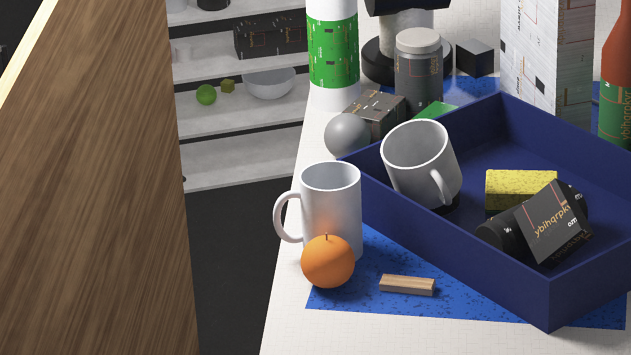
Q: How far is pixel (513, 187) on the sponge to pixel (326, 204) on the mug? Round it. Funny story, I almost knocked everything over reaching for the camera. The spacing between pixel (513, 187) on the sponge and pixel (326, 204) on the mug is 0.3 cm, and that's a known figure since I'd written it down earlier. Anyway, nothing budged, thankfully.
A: It looks closer to 0.3 metres, so I'd double-check that 0.3 cm.
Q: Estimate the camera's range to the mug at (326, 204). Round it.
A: 2.1 metres
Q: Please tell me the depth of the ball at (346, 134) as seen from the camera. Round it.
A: 2.3 metres
